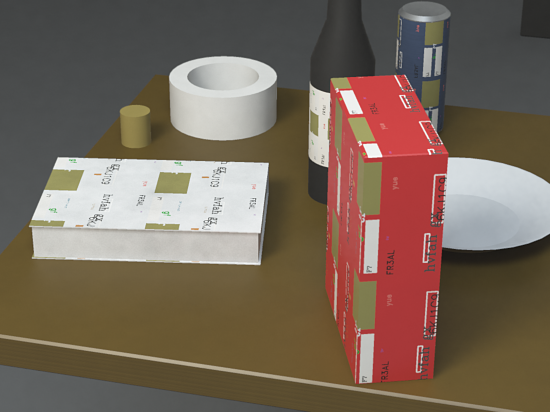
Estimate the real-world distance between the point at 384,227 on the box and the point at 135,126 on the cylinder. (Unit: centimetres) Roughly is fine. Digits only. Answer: 48
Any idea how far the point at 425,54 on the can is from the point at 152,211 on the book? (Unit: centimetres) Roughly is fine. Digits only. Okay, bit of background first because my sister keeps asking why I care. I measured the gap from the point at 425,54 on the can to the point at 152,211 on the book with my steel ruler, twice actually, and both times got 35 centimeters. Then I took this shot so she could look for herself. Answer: 35
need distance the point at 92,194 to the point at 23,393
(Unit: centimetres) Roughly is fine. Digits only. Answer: 105
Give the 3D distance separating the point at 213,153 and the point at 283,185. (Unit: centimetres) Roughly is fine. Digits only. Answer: 10
